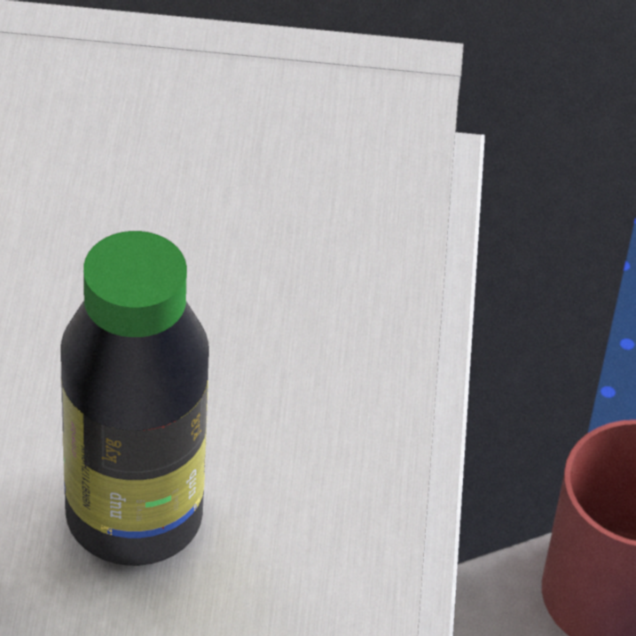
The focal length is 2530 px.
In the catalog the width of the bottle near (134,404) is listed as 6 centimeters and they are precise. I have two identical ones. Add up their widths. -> That would be 12 centimeters.
